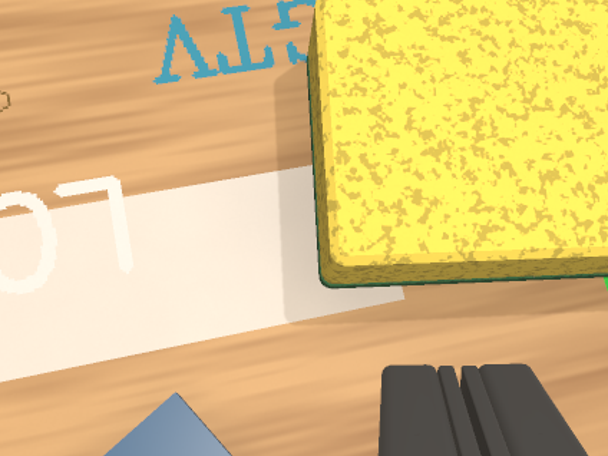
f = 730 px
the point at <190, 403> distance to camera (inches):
8
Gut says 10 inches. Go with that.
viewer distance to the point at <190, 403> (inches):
8
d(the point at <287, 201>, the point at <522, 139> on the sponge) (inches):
3
